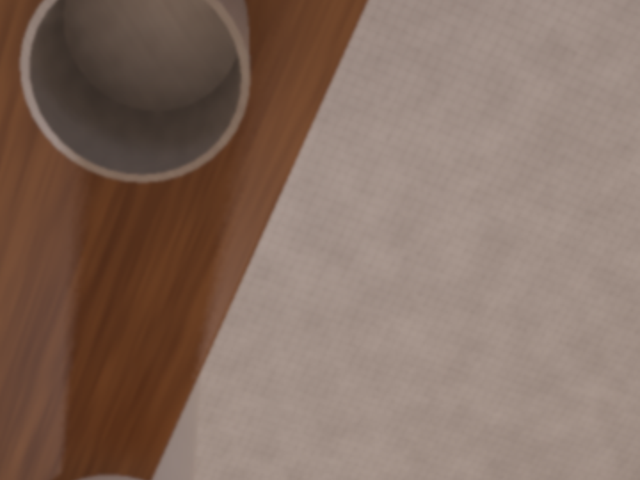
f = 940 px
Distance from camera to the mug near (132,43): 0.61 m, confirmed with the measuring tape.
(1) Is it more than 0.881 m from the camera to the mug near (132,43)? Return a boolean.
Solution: false
